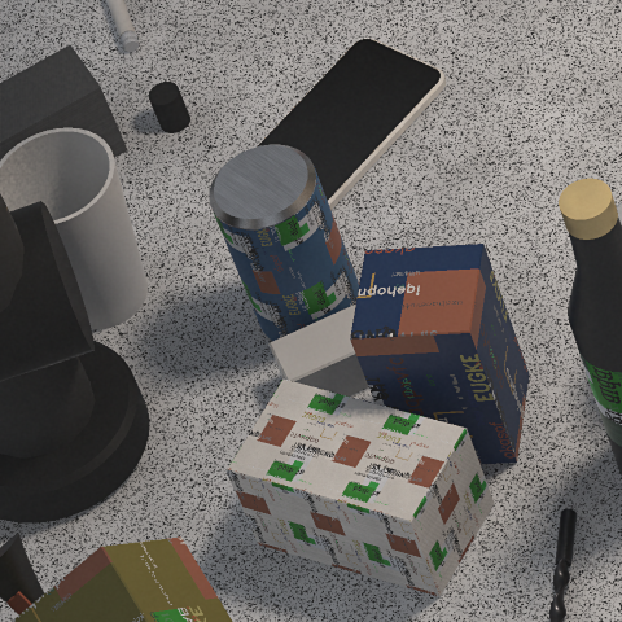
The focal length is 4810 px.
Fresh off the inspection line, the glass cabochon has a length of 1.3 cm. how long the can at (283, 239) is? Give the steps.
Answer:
Distance ≈ 289.4 cm
Edges: (247, 151), (317, 320)
Apparent size = √((317 − 247)² + (320 − 151)²) = 183 px
Physical size = distance × apparent size / focal length = 289.4 × 183 / 4810 = 11.0 cm
